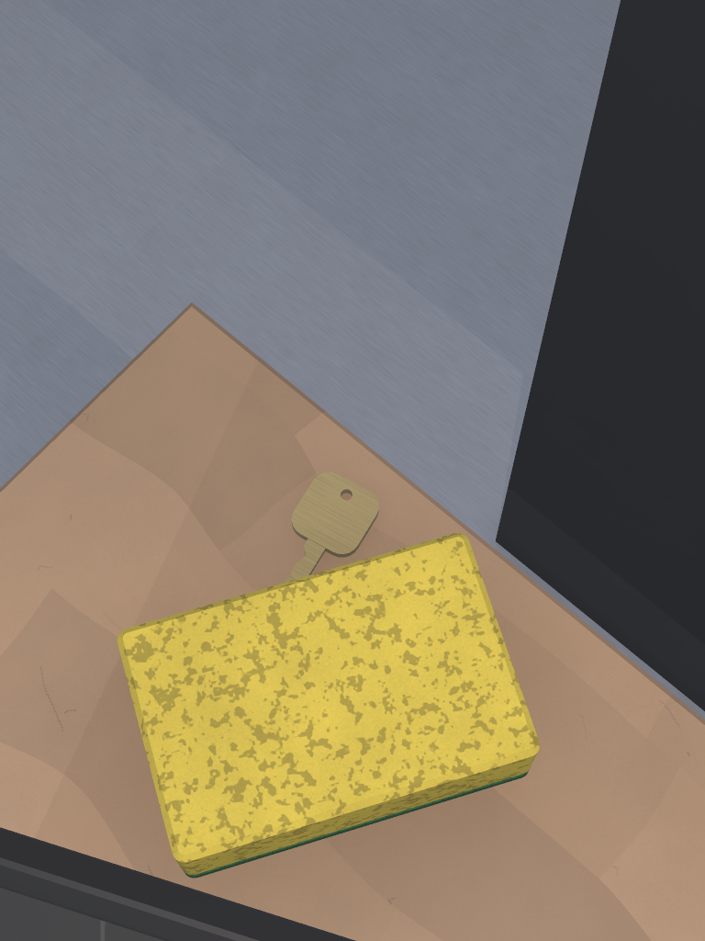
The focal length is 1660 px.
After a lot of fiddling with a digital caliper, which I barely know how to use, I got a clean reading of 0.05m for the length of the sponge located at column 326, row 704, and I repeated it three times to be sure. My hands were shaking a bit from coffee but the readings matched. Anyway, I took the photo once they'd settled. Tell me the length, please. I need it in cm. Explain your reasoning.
Actual size = 5.0 cm (as stated)
No estimate is needed, so the answer is 5.0 cm.
